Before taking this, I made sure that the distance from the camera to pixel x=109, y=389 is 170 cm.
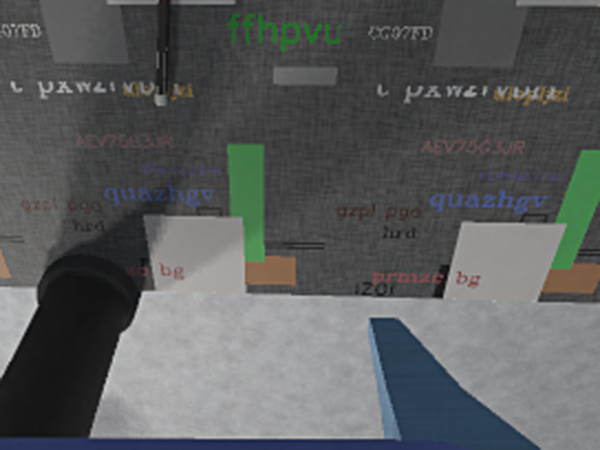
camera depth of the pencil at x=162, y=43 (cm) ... 34.7
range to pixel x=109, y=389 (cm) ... 170
